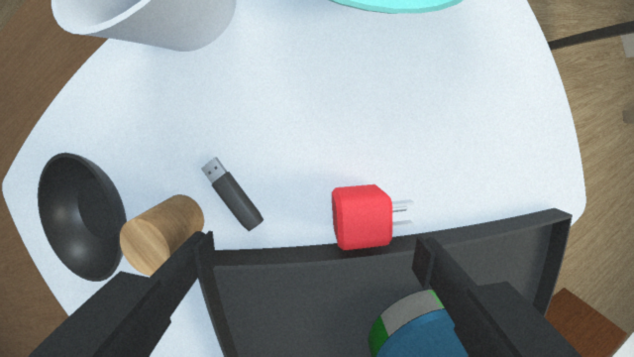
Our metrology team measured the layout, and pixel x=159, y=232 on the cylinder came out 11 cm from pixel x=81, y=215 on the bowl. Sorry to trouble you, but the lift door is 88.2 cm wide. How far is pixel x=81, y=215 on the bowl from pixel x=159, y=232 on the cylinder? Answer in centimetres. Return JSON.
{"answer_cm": 11}
